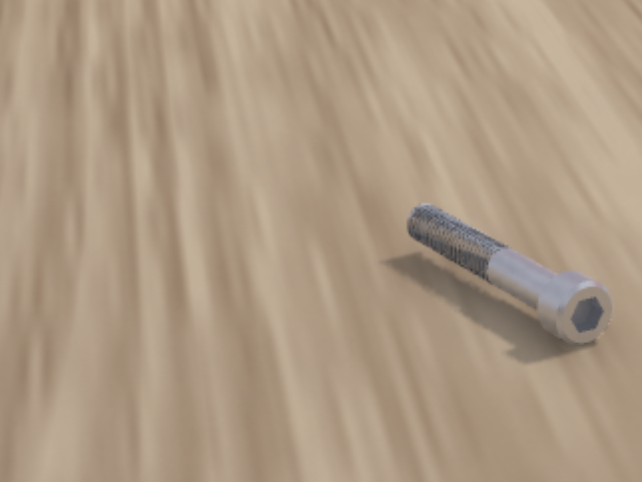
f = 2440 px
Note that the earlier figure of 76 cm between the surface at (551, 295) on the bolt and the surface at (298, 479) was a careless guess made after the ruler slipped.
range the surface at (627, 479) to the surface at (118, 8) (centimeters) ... 23.9
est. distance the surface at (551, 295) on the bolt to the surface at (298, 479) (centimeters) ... 5.2
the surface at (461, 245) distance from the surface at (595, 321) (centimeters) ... 2.9
